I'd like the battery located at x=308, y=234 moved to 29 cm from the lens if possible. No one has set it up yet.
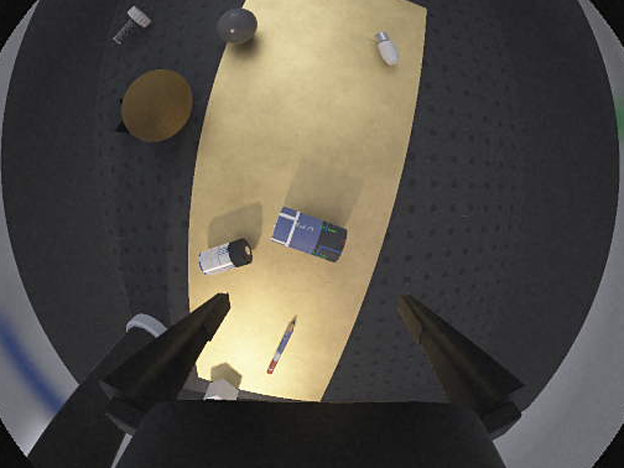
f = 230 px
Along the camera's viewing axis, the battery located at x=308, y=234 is 19 cm out.
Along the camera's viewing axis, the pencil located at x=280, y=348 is 25 cm out.
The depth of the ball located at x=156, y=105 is 13 cm.
